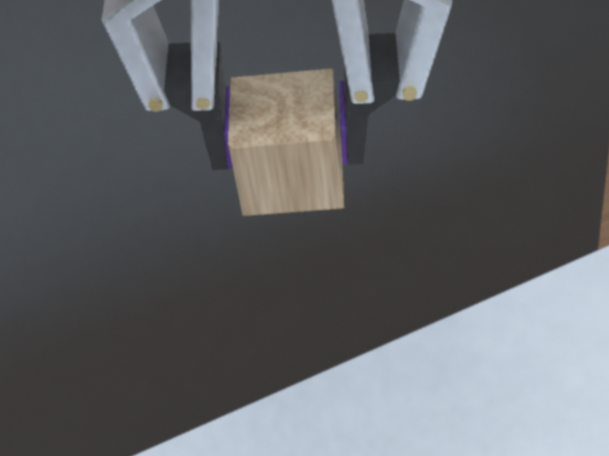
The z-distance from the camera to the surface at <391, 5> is 81.2 centimetres.
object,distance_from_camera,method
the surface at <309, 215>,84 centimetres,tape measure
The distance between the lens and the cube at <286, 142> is 41.2 centimetres.
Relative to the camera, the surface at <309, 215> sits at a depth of 84 centimetres.
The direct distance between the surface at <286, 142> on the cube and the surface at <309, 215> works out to 42.9 centimetres.
